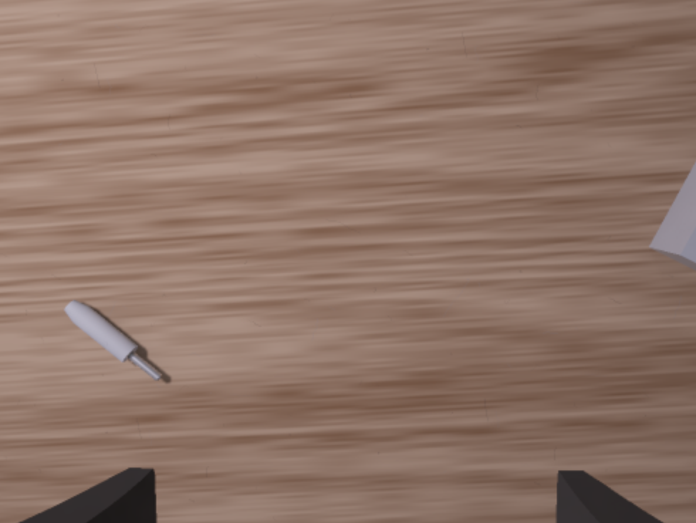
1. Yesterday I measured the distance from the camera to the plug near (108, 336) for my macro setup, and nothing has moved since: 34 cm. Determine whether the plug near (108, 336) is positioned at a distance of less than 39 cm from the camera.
yep
